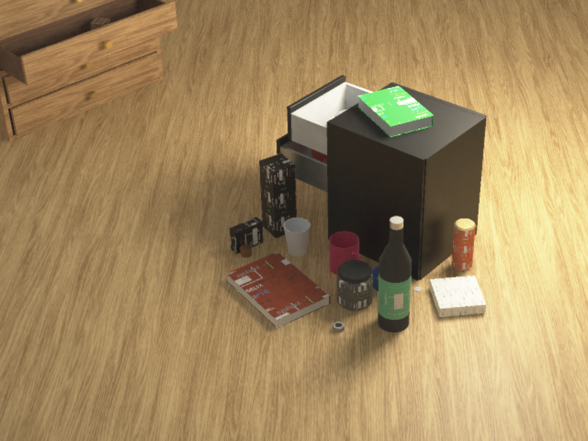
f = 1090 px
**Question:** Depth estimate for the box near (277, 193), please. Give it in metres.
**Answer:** 2.86m or so.

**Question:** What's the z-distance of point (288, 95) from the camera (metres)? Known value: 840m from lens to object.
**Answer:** I think there's been a mix-up: it looks like 3.62m, not 840m.

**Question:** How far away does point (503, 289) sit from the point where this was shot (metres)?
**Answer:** That's 2.73m.

